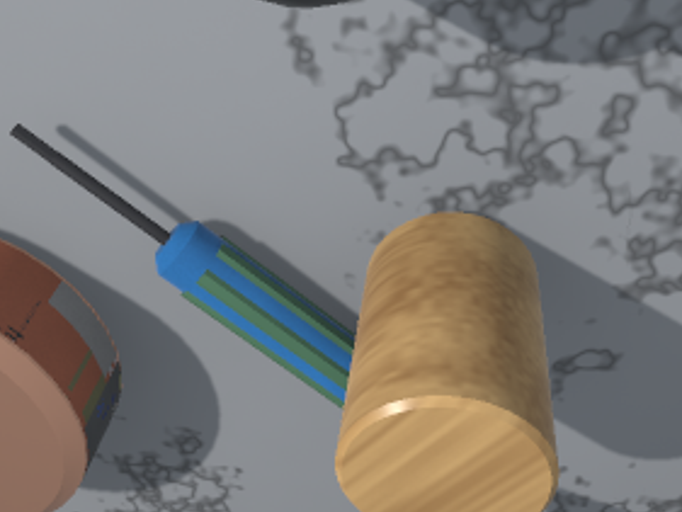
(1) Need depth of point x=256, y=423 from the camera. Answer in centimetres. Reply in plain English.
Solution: The z-distance from the camera to point x=256, y=423 is 23.2 cm.
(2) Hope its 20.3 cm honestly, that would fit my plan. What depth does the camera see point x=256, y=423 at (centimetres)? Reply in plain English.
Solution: The range from the camera to point x=256, y=423 is 23.2 cm.
